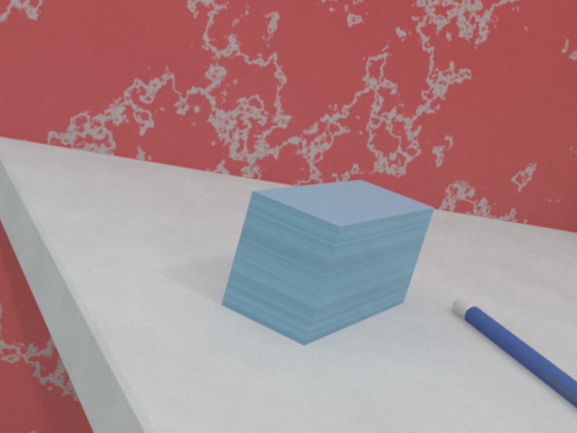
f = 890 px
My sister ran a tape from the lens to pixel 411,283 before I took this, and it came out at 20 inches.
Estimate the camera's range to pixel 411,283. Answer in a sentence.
It's 20 inches, as stated.
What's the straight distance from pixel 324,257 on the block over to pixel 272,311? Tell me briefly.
Straight line: 1.4 inches.
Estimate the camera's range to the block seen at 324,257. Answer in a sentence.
The camera is 14.3 inches from the block seen at 324,257.
